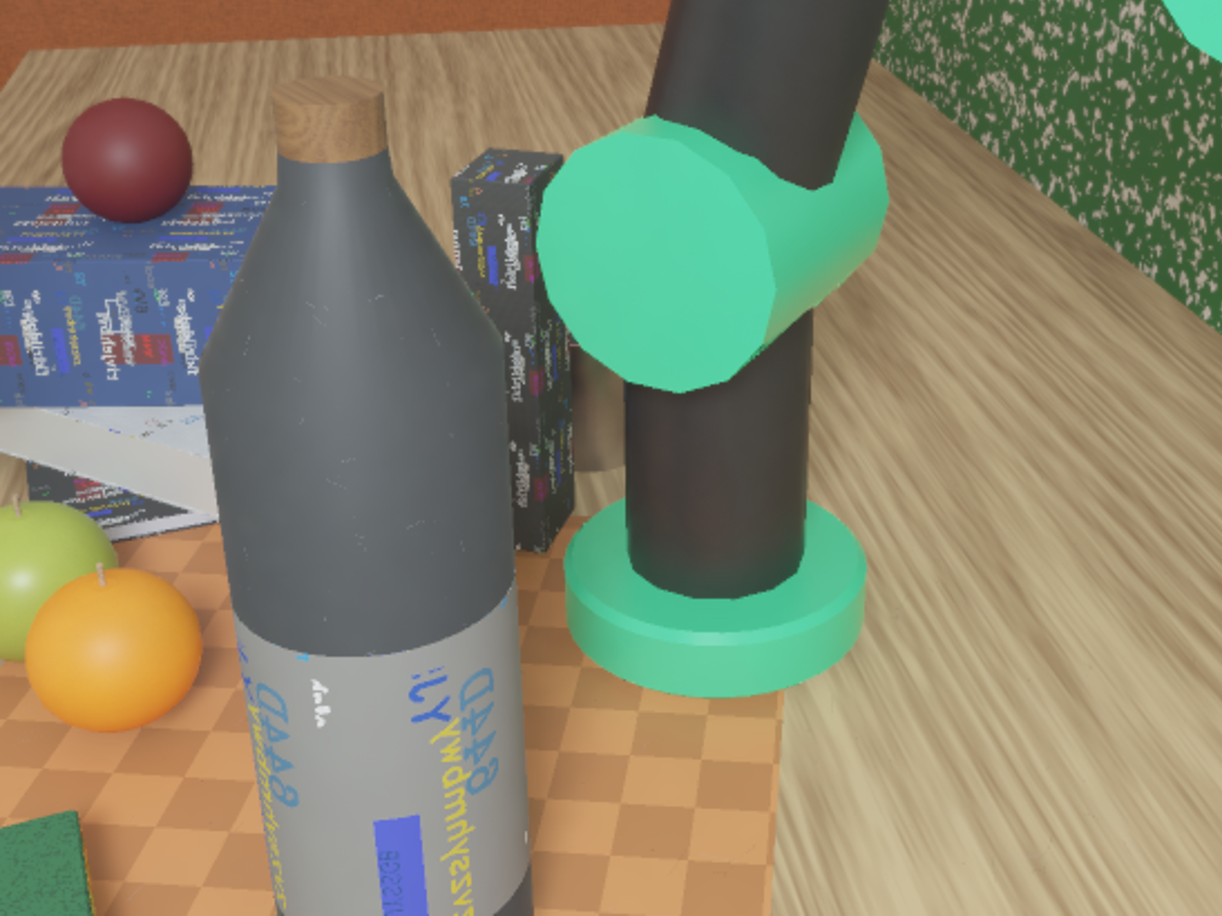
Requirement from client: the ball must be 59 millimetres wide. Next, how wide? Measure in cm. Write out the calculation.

Depth ≈ 83.6 cm
Edges: (80, 113), (173, 207)
Apparent size = √((173 − 80)² + (207 − 113)²) = 132 px
Focal length ≈ 1590 px
True size = depth × apparent size ÷ focal length = 83.6 × 132 ÷ 1590 = 6.9 cm
